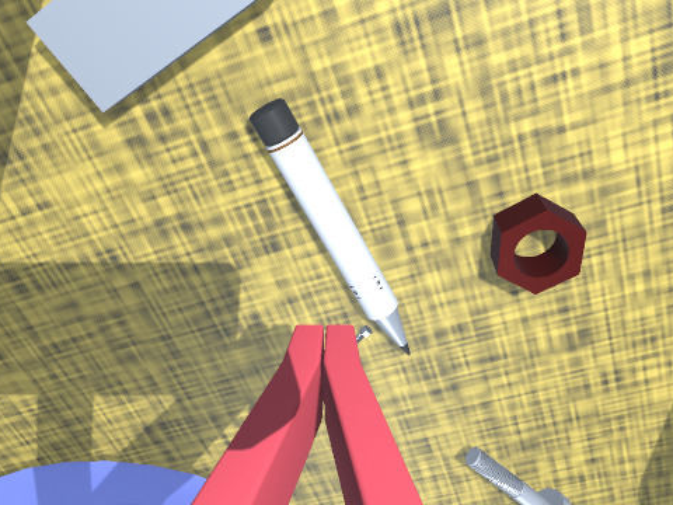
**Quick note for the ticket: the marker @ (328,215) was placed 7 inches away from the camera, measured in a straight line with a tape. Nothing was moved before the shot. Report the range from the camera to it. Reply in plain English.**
Depth: 7 inches.

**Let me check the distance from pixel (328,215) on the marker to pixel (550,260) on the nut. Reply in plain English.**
Straight line: 3 inches.

